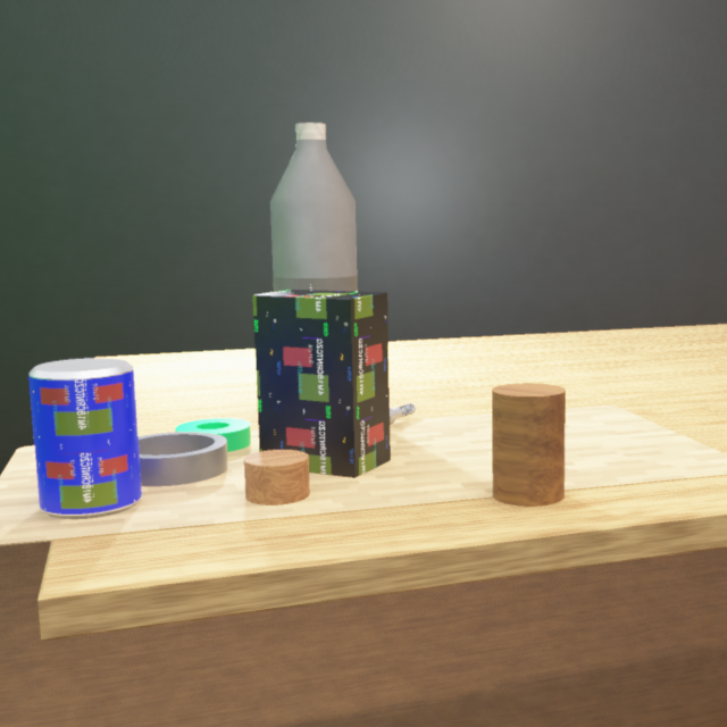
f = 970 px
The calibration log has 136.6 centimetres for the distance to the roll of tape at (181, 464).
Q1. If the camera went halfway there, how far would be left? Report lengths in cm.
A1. 68.3 cm

